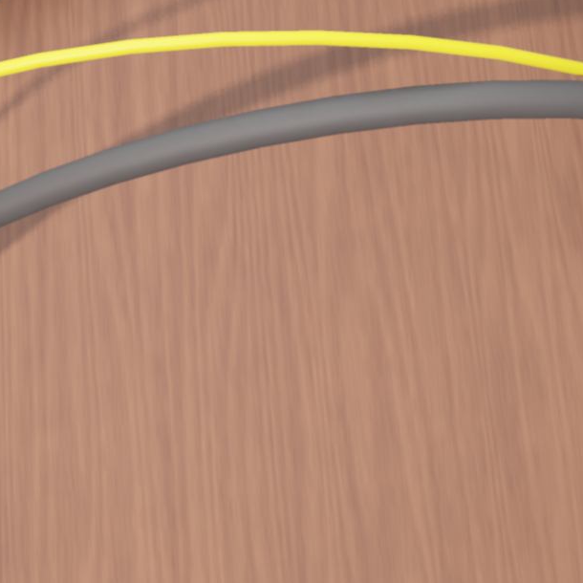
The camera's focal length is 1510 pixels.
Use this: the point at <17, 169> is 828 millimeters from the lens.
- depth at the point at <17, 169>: 828 millimeters
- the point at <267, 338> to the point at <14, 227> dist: 151 millimeters
